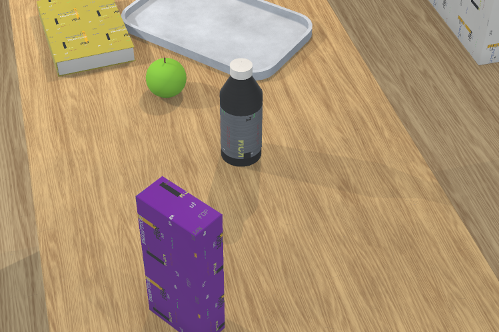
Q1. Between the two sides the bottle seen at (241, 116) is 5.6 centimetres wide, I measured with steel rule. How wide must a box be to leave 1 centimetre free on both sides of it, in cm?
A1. 7.6 centimetres

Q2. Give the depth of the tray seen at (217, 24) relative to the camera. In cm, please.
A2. 144.3 centimetres

